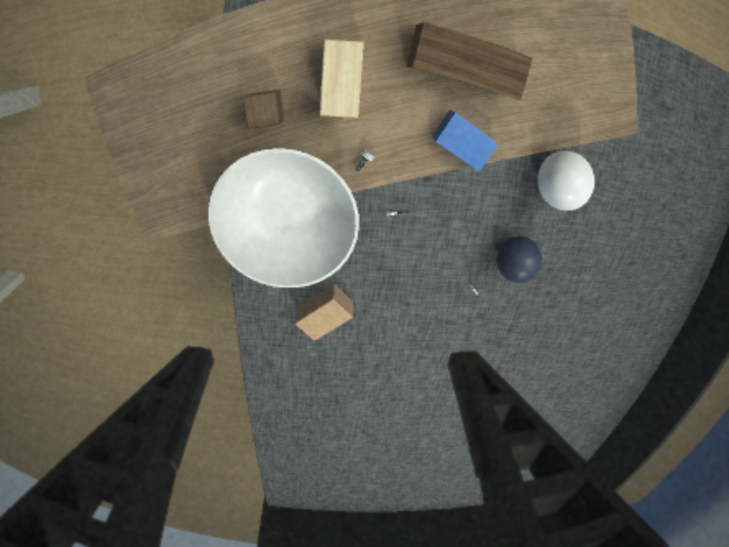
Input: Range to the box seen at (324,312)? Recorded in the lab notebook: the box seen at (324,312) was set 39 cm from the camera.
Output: The camera is 39 cm from the box seen at (324,312).
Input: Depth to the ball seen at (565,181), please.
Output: 30 cm from the camera.
